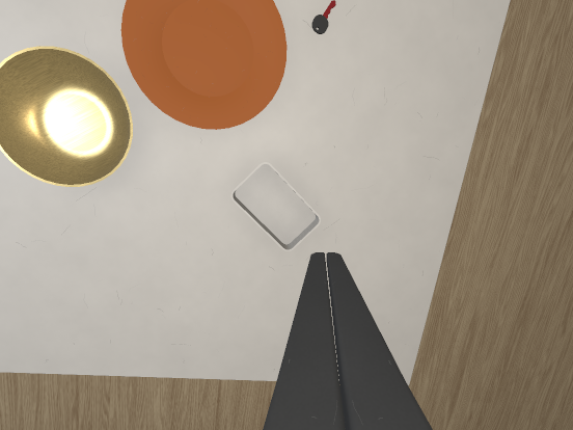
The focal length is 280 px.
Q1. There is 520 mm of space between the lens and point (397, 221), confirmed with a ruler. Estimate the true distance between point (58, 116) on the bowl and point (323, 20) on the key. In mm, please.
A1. around 434 mm

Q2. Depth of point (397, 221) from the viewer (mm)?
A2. 520 mm

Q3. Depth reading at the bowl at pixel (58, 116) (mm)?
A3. around 442 mm

